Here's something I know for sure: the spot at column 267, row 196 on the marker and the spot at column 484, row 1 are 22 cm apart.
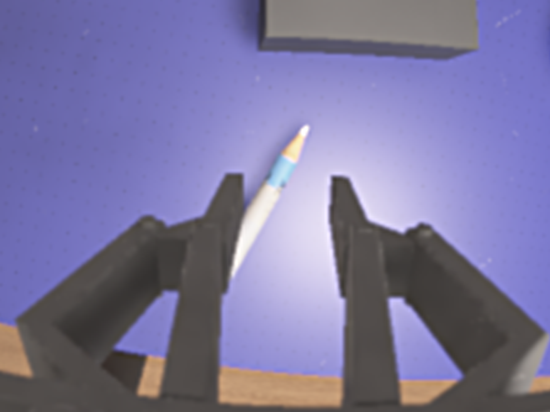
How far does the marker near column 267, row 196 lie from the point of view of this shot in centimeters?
31.4 cm.

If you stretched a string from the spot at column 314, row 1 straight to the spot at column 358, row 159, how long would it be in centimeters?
11.3 cm.

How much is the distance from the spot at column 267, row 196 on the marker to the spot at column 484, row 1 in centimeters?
22 cm.

